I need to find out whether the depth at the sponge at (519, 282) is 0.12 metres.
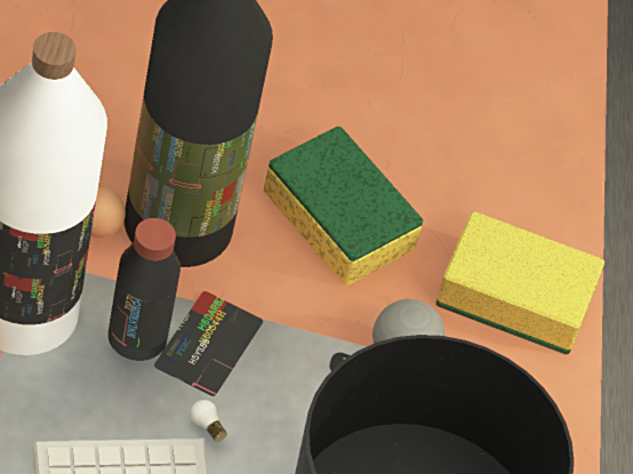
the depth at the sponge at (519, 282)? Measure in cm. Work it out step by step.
Real size ≈ 11.3 cm
Endpoints: (452, 257), (587, 308)
Size in the image = √((587 − 452)² + (308 − 257)²) = 144 px
Focal length ≈ 3350 px
Depth = focal length × real size / size in the image = 3350 × 11.3 / 144 = 262.9 cm
